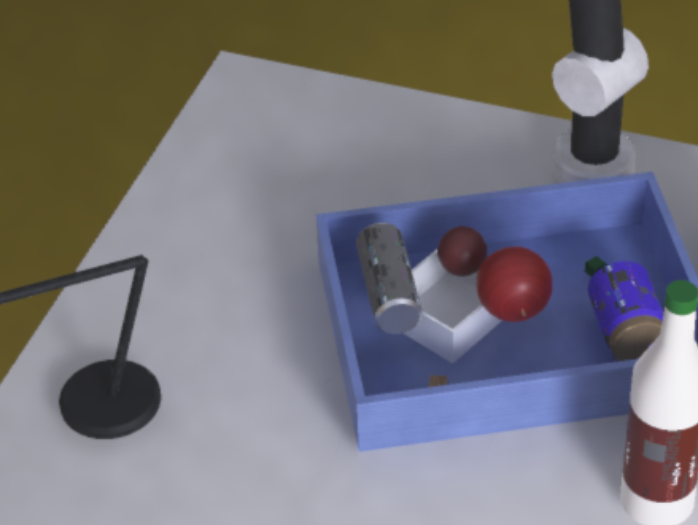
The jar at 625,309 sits 6.9 ft from the camera.
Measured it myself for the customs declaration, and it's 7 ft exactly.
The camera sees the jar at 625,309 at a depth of 7 ft.
